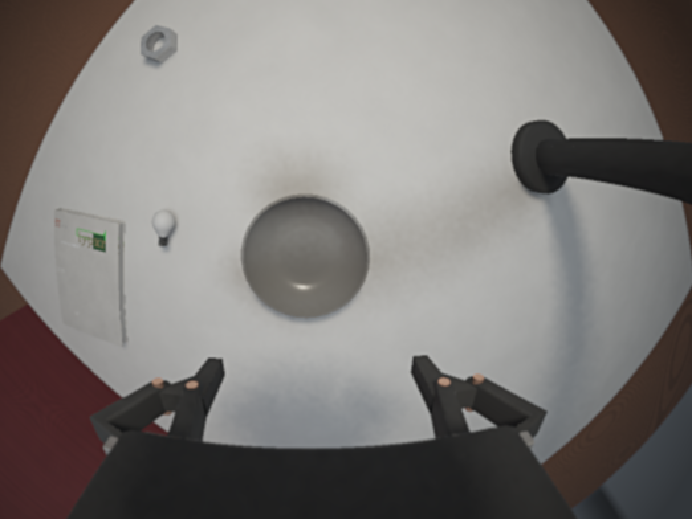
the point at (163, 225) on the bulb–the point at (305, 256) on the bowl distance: 16 cm
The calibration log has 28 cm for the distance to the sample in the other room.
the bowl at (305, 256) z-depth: 34 cm
